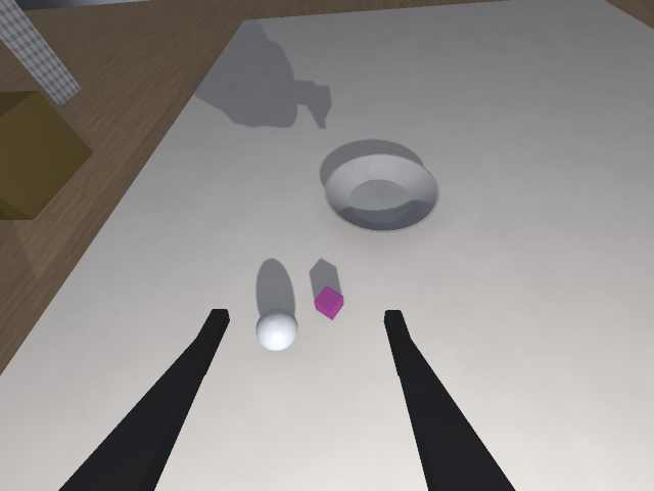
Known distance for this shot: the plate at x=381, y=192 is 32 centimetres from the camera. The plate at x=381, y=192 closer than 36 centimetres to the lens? Yep.
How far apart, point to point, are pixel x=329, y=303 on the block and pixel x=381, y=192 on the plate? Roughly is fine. 15 centimetres.
